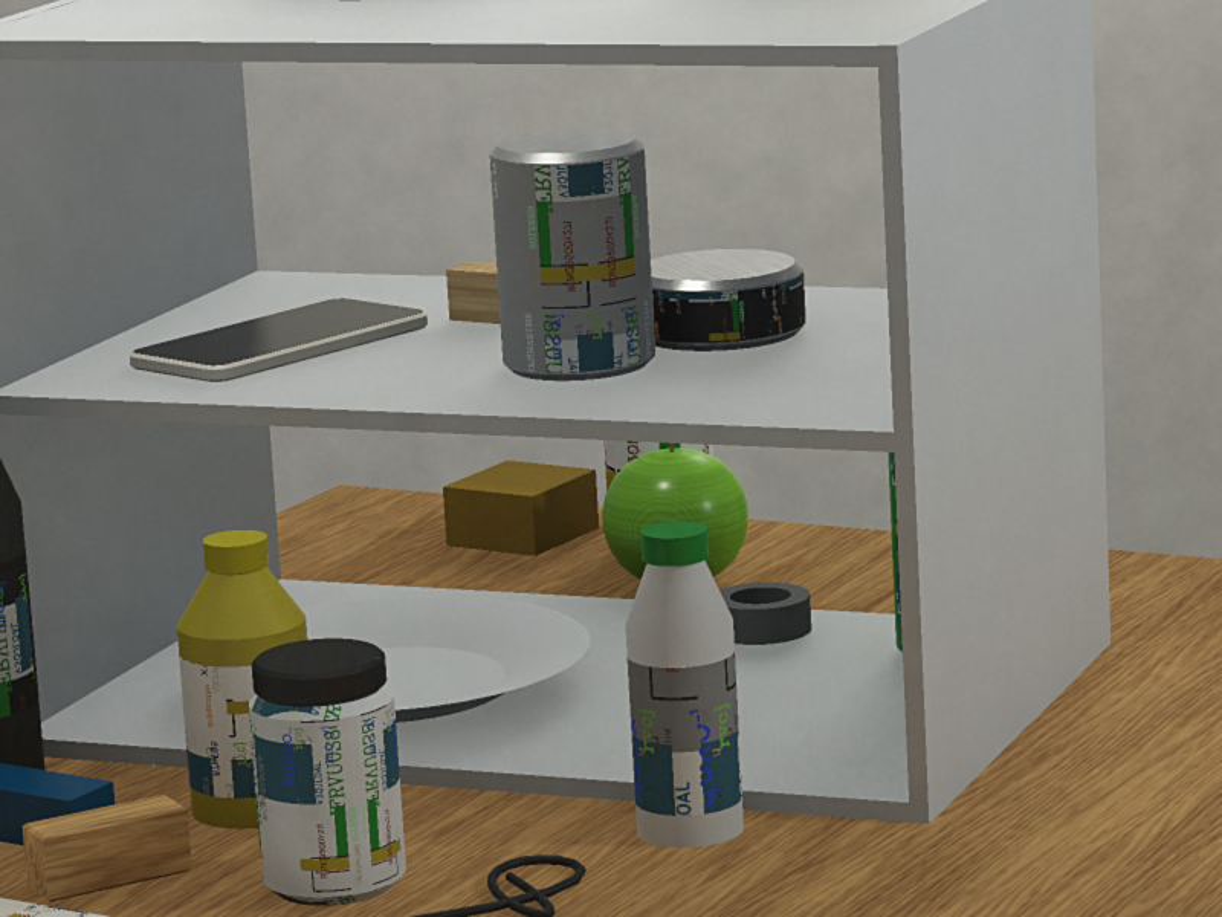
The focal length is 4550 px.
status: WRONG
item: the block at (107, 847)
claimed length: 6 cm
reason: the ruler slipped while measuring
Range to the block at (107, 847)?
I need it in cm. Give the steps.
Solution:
Physical span ≈ 7.4 cm
Edge pixels: (26, 865), (188, 830)
Span in the image = √((188 − 26)² + (865 − 830)²) = 166 px
Depth = focal length × physical span ÷ span in the image = 4550 × 7.4 ÷ 166 = 202.8 cm
